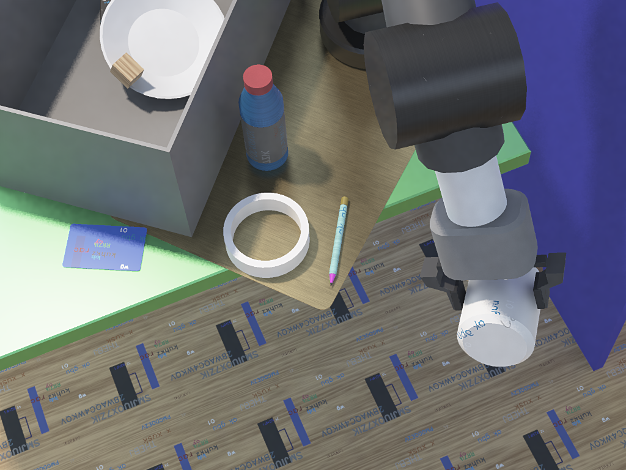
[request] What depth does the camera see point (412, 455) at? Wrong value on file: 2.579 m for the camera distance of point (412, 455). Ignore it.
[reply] about 2.041 m
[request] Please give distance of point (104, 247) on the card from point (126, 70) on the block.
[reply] about 0.204 m
